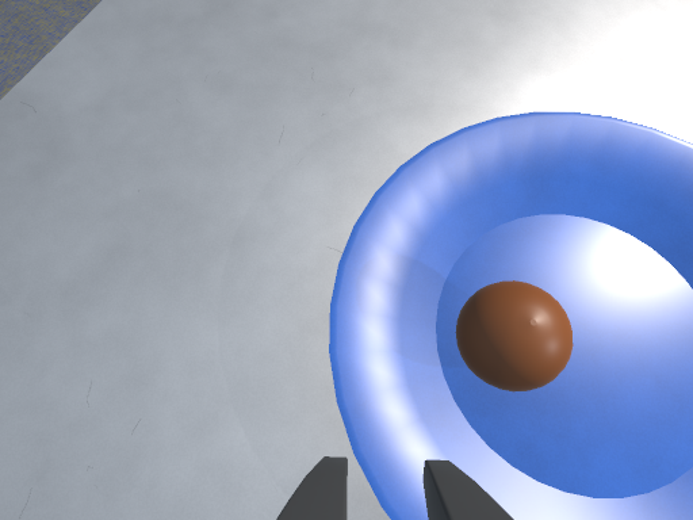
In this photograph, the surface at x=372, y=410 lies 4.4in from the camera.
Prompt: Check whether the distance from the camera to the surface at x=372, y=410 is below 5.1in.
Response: yes

